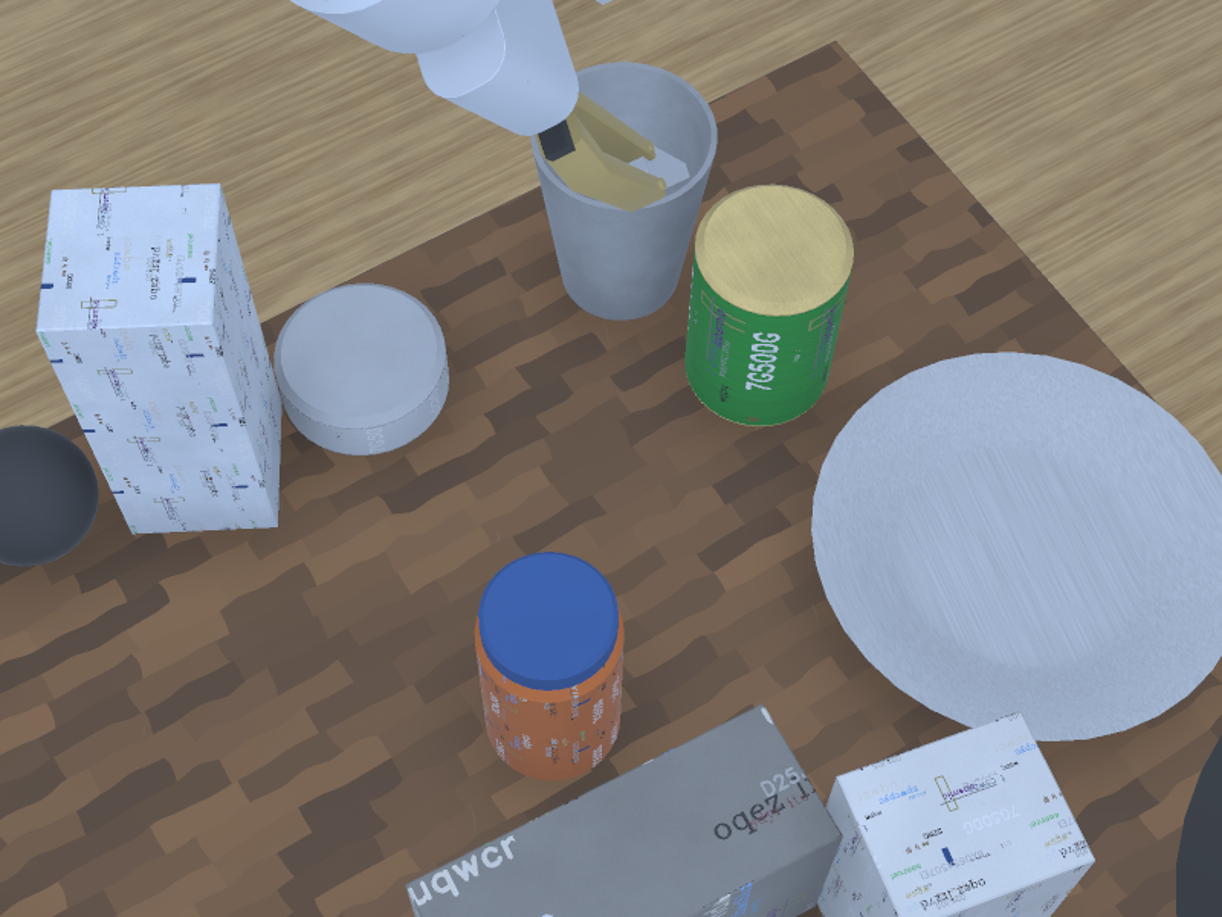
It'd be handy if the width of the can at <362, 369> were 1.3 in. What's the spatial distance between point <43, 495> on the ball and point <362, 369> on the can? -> 6.4 in
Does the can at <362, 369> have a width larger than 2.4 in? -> yes
